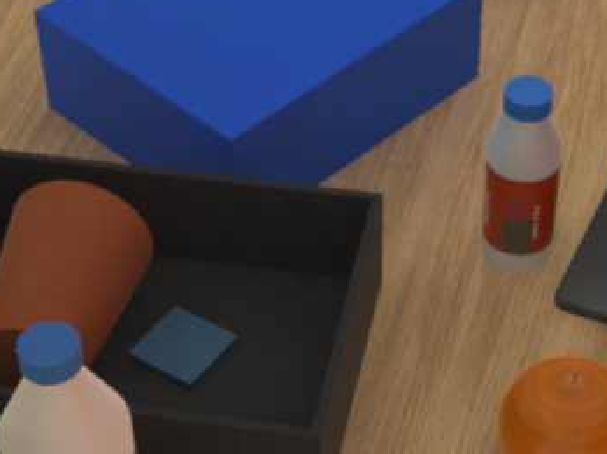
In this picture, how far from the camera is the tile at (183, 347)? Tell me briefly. It's roughly 109 centimetres from the lens.
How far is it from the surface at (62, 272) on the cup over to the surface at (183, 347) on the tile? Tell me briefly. About 10 centimetres, straight-line.
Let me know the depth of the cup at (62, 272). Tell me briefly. Approximately 104 centimetres.
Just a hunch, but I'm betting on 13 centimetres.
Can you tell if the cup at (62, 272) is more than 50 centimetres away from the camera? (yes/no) yes
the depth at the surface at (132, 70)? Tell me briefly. 117 centimetres from the camera.
